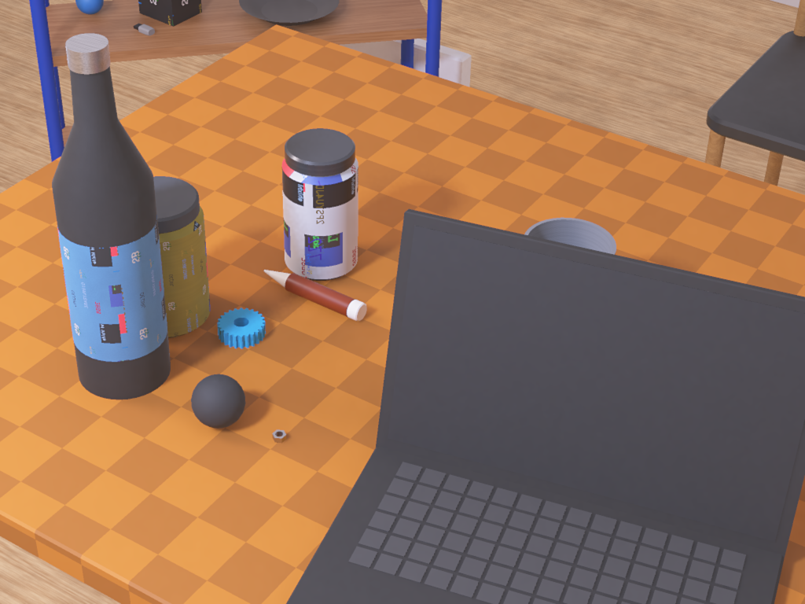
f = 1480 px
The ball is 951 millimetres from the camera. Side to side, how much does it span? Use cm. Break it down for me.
Depth ~ 95.1 cm (as stated)
Opposite edges: (191, 401), (244, 401)
Apparent size = 244 - 191 = 53 px
Physical size = depth * apparent size / focal length = 95.1 * 53 / 1480 = 3.4 cm
